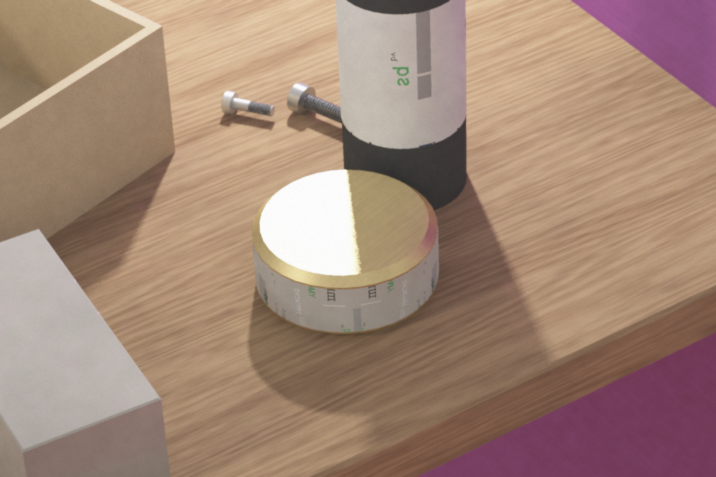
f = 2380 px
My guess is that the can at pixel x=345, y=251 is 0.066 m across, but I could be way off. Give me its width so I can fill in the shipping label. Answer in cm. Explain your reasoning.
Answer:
Distance from the camera ~ 107.5 cm
Opposite edges: (253, 254), (437, 250)
Span in pixels = sqrt((437 - 253)**2 + (254 - 250)**2) = 184 px
Physical span = distance from the camera * span in pixels / focal length = 107.5 * 184 / 2380 = 8.3 cm
